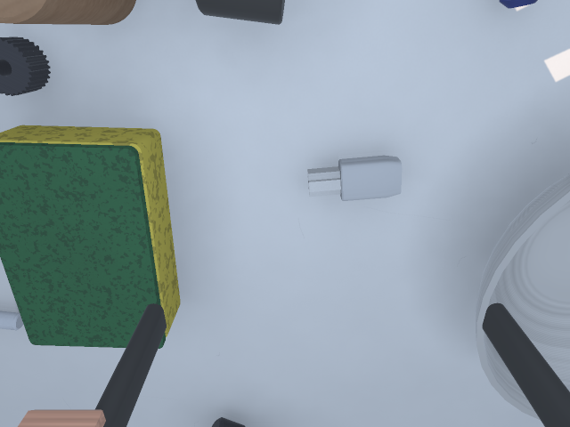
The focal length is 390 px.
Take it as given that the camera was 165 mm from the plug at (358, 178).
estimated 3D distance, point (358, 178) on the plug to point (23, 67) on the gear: 138 mm
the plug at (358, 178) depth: 165 mm
